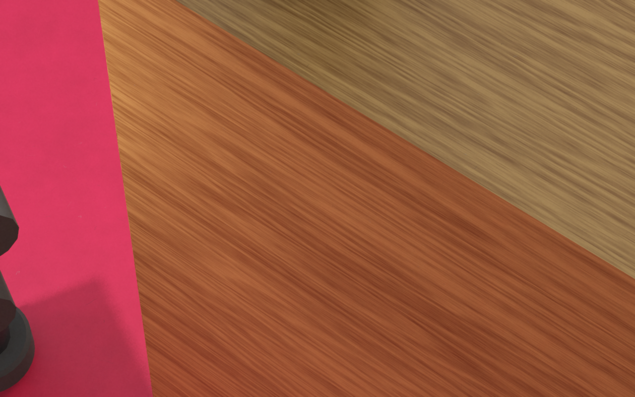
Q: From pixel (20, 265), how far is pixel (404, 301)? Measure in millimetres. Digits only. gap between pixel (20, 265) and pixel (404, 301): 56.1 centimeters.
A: 561
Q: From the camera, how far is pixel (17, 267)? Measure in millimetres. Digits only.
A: 1193
